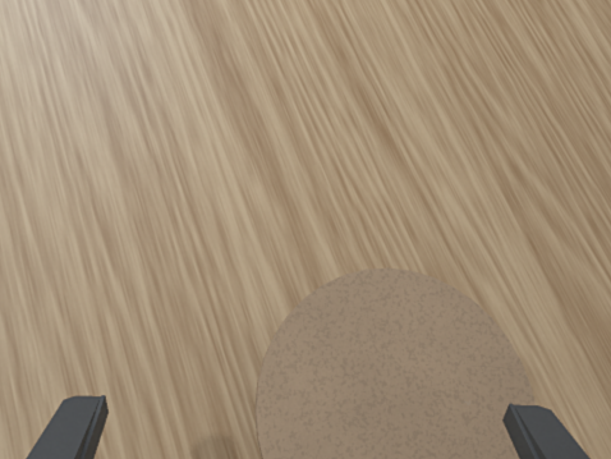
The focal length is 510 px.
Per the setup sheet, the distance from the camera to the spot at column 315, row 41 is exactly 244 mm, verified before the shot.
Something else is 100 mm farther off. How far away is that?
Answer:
344 mm.
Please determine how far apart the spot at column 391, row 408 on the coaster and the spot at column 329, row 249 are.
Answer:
64 mm.
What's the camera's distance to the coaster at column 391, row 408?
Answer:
188 mm.
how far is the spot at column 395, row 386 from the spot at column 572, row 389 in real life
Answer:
75 mm.
